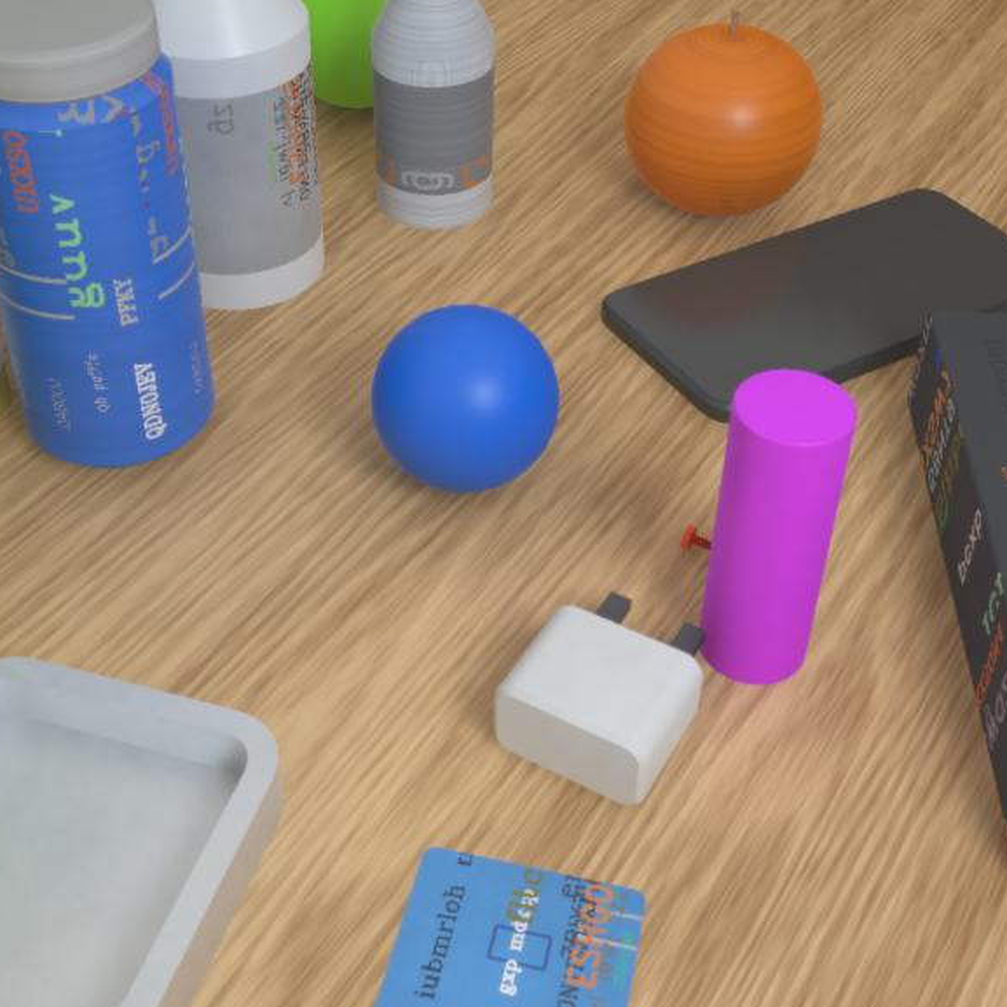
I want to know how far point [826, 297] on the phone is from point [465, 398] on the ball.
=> 170 mm
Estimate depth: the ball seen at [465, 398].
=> 427 mm
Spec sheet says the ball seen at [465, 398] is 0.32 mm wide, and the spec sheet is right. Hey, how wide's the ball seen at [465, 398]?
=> That 0.32 mm doesn't fit this picture. I'd estimate 55 mm.
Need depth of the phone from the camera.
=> 532 mm
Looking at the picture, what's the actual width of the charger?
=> 44 mm
